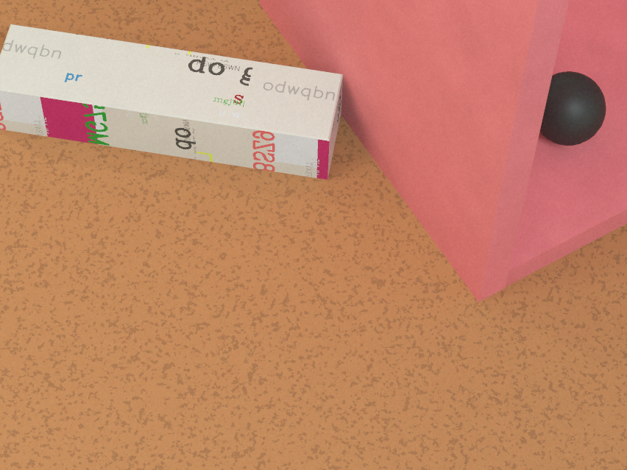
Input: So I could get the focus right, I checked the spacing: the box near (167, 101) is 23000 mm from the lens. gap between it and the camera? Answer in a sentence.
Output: 23000 mm can't be right. It looks like about 918 mm.
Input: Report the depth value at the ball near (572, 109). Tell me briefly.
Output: About 903 mm.
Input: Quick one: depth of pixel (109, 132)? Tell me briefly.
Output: 937 mm, roughly.
